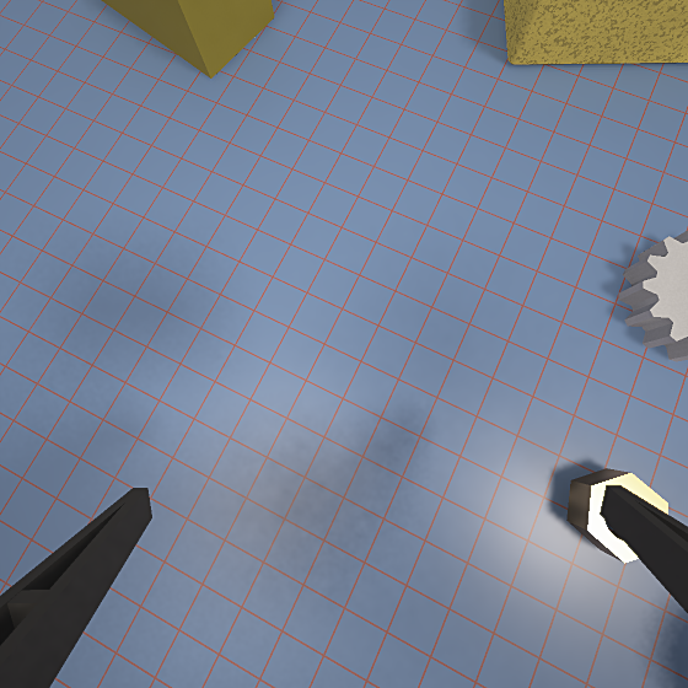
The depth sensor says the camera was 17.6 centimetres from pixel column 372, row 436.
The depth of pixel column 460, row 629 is 15.9 centimetres.
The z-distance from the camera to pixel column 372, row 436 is 17.6 centimetres.
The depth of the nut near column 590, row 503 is 15.2 centimetres.
